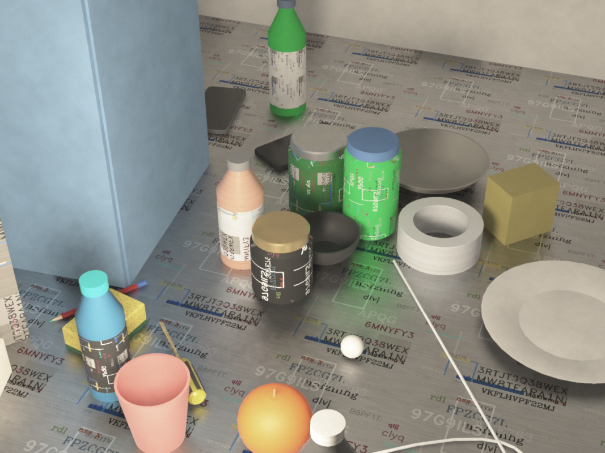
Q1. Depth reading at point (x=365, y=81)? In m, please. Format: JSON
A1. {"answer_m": 1.688}

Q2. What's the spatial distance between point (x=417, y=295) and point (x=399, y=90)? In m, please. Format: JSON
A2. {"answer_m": 0.557}

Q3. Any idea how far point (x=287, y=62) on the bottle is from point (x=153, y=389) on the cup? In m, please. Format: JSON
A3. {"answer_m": 0.688}

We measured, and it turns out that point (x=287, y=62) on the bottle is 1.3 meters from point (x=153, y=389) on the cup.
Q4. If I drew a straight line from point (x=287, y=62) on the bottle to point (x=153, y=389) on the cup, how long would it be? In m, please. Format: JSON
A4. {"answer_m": 1.3}

